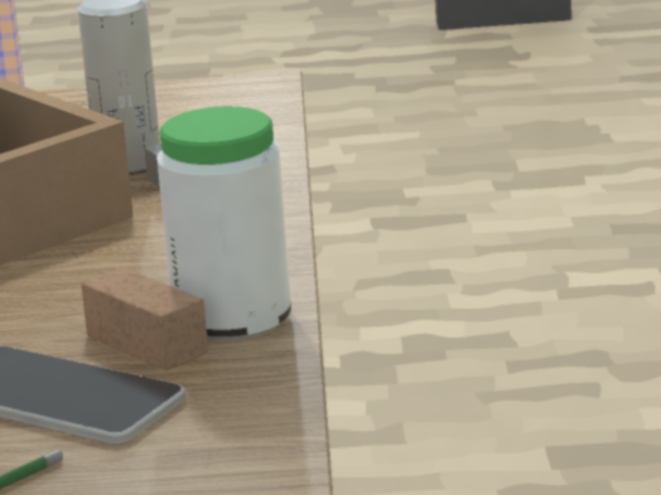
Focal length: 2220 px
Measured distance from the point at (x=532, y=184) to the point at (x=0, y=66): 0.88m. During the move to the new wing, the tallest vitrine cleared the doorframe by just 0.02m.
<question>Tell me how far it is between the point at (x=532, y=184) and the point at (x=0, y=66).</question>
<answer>That's given as 0.88m.</answer>
